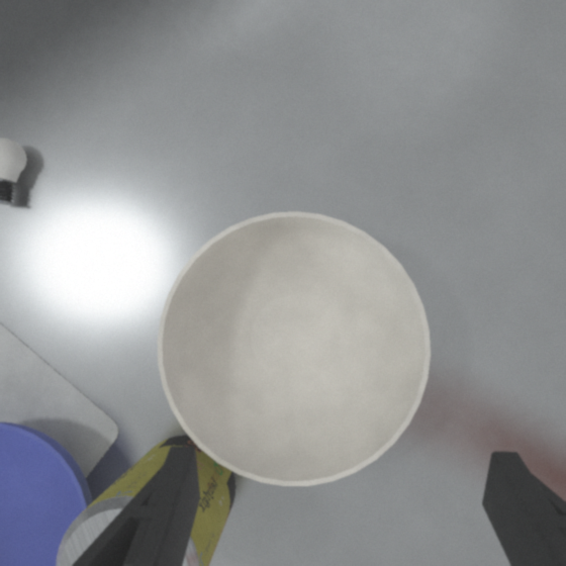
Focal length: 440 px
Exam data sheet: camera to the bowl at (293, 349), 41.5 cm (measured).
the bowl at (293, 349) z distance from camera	41.5 cm
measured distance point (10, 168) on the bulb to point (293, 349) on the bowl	32.2 cm
